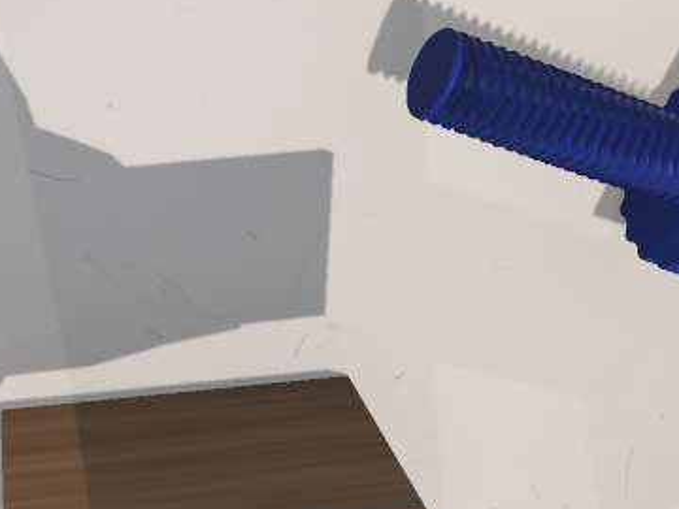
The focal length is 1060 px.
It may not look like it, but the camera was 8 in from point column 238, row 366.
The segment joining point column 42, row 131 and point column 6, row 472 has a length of 2 in.
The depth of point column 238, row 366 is 8 in.
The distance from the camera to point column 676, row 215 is 8 in.
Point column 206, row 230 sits 7 in from the camera.
